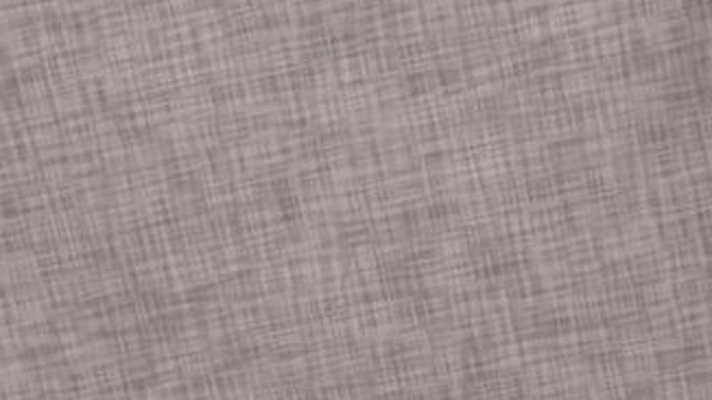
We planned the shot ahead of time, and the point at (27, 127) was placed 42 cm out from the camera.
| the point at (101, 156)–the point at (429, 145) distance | 14 cm |
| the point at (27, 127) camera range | 42 cm |
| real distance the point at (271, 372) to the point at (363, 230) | 8 cm |
